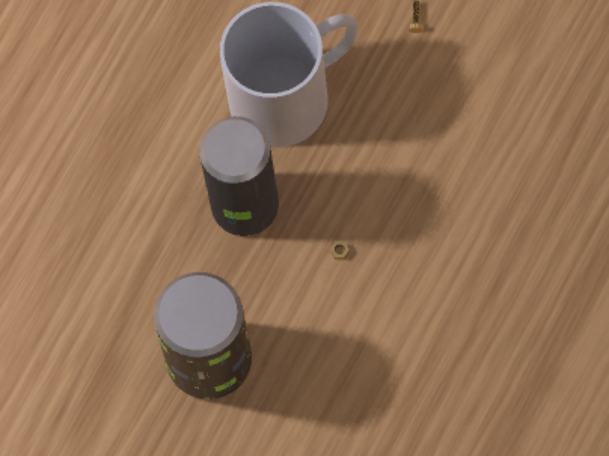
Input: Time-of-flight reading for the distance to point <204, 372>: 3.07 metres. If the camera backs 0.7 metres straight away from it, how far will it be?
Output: 3.77 metres
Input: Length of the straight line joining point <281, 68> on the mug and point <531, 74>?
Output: 0.22 metres
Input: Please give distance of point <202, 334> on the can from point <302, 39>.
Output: 0.31 metres
